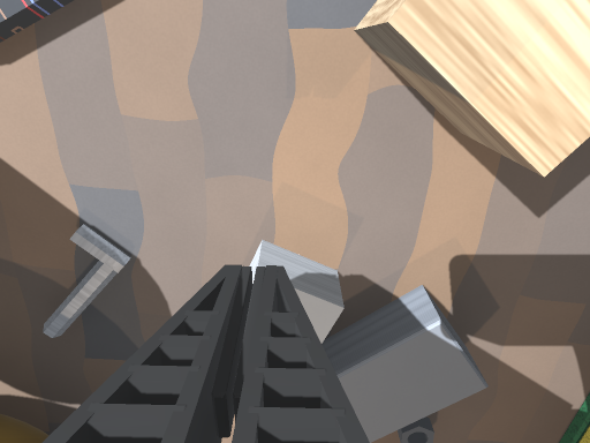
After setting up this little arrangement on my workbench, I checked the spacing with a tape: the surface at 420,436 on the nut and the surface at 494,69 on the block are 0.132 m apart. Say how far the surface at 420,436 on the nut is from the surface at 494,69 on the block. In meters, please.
0.132 m
